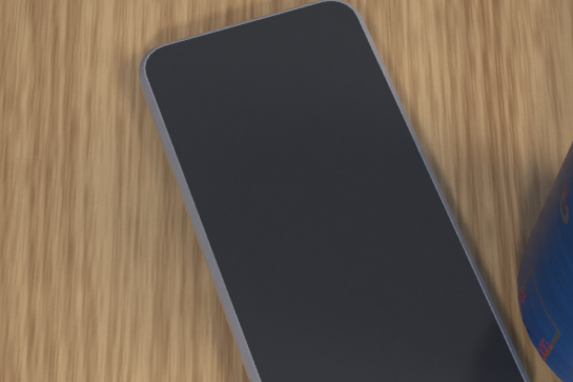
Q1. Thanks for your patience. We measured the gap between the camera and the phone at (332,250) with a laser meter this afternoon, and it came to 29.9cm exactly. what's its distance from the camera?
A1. It's 29.9cm away.

